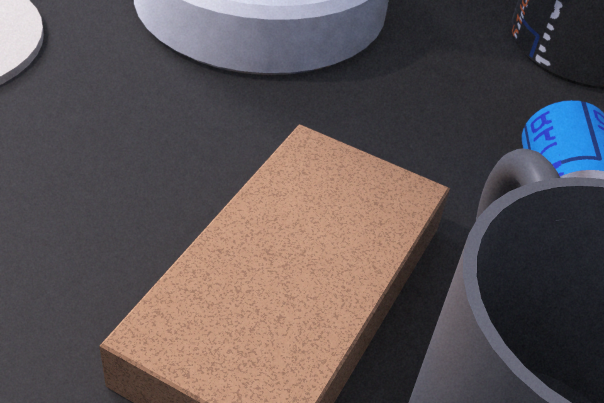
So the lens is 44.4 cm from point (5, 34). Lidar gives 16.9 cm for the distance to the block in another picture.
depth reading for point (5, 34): 44.4 cm
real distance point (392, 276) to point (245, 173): 10.8 cm
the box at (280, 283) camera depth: 30.7 cm
